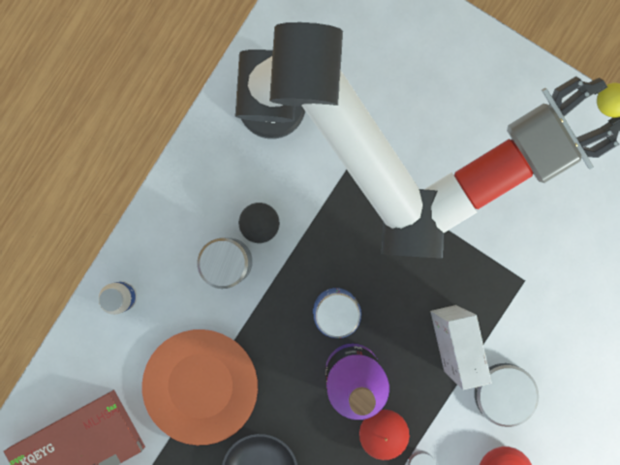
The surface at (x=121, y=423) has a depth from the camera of 1.5 m.
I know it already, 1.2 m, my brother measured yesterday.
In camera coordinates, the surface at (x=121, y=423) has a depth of 1.2 m.
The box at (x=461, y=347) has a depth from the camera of 1.1 m.
